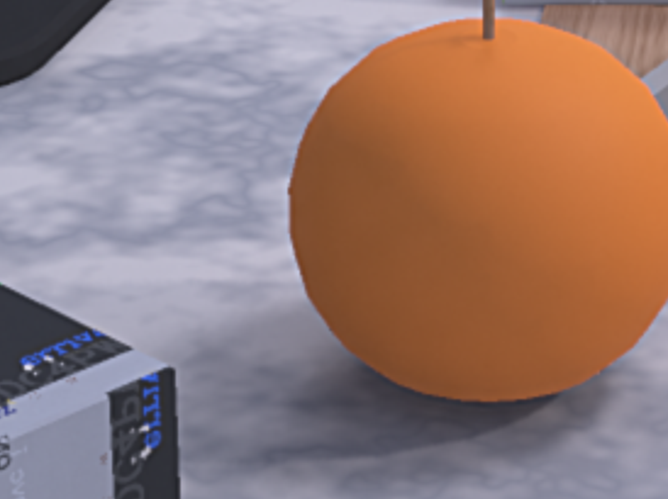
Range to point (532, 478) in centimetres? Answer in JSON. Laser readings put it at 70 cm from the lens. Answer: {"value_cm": 70}
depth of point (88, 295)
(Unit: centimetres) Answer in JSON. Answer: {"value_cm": 77.9}
